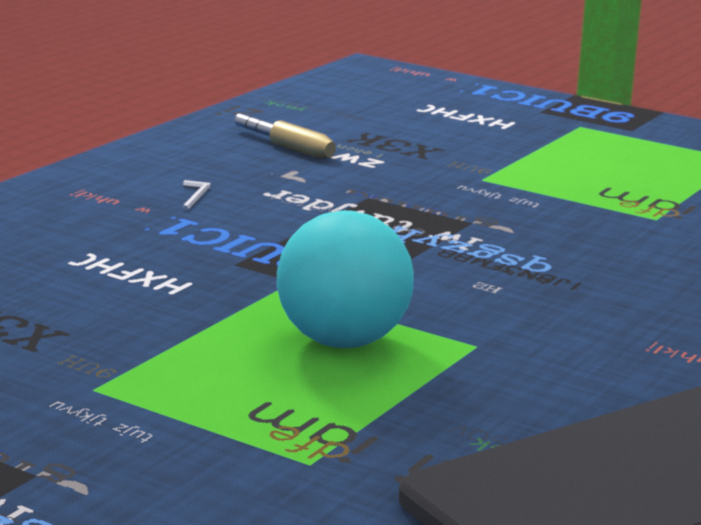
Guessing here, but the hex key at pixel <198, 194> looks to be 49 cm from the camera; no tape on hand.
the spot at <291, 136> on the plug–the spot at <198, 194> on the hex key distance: 8.4 cm.
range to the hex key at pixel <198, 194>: 73.7 cm.
